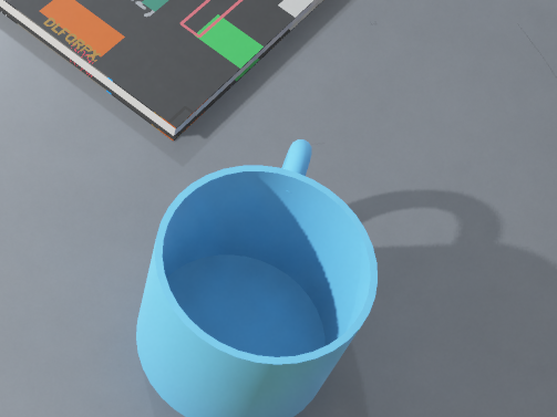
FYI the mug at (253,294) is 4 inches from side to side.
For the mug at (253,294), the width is 4 inches.
